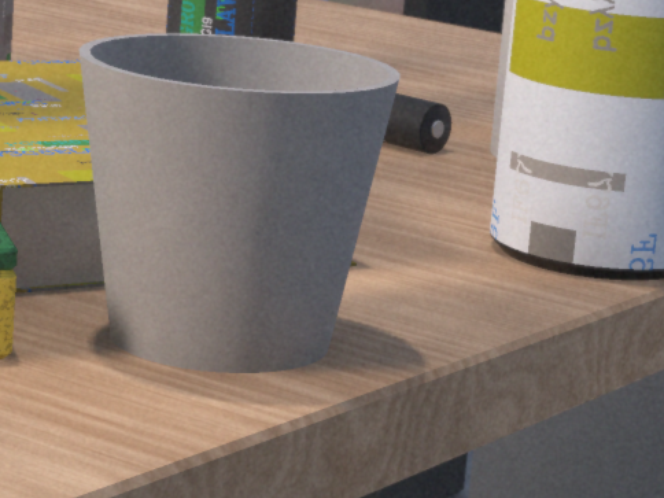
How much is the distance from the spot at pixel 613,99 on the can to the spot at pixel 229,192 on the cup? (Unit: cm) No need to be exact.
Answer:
18
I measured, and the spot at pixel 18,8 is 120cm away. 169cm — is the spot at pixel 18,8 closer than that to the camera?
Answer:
yes
